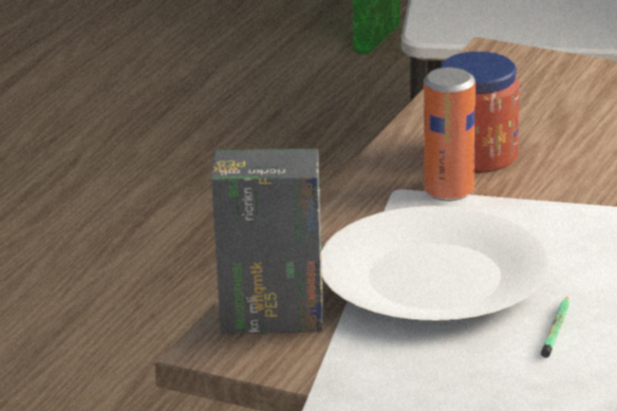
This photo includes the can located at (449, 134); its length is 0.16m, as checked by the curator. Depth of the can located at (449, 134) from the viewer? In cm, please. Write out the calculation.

Physical size ≈ 16.0 cm (given)
Endpoints: (449, 68), (449, 200)
Size in pixels = 200 - 68 = 132 px
Focal length ≈ 2310 px
Depth = focal length * physical size / size in pixels = 2310 * 16.0 / 132 = 280.0 cm
